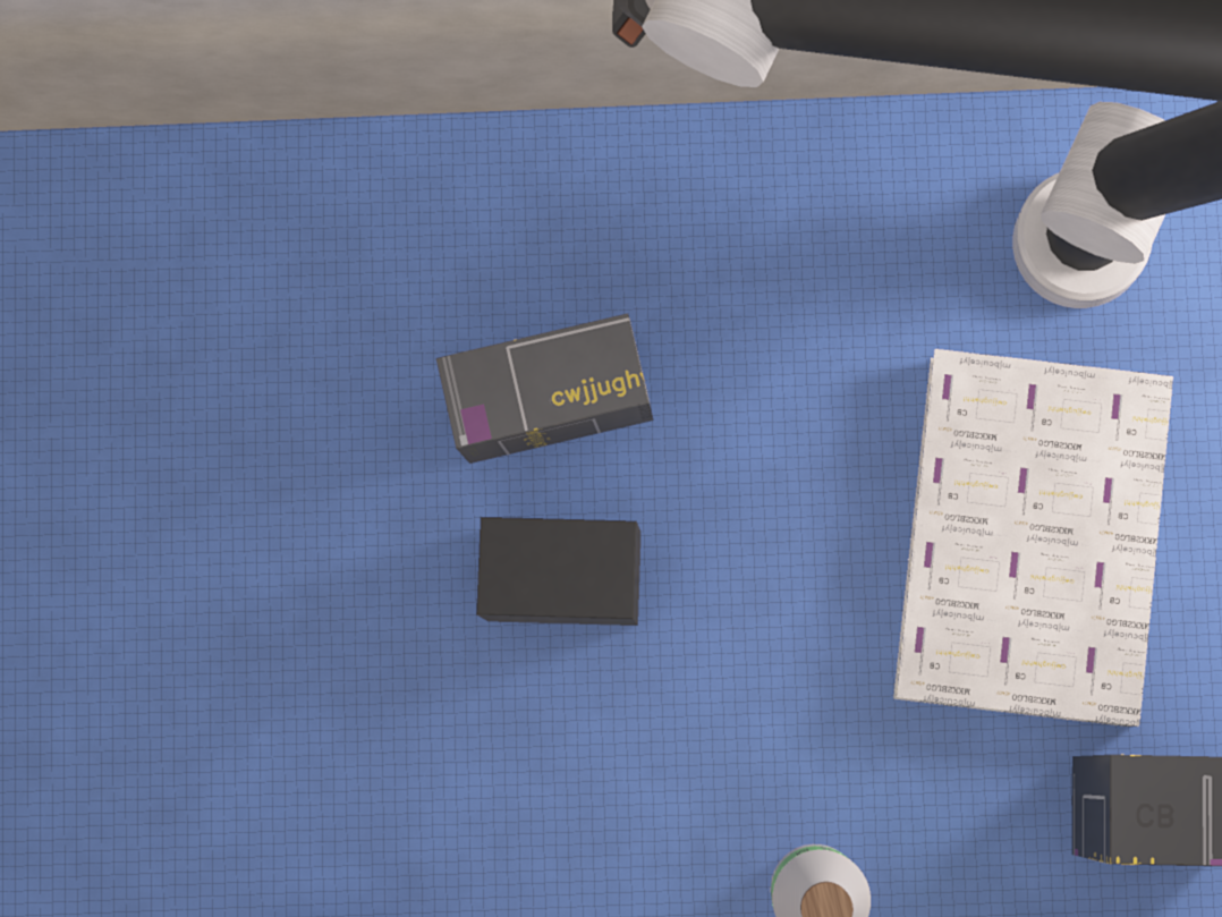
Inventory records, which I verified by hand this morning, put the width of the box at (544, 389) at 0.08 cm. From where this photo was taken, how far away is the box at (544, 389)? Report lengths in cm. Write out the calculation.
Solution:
0.08 cm can't be right, so I'll go by the picture.
Actual size ≈ 7.6 cm
Edges: (531, 335), (556, 442)
Size in the image = √((556 - 531)² + (442 - 335)²) = 110 px
Focal length ≈ 2330 px
Distance = focal length · actual size / size in the image = 2330 · 7.6 / 110 = 161.0 cm
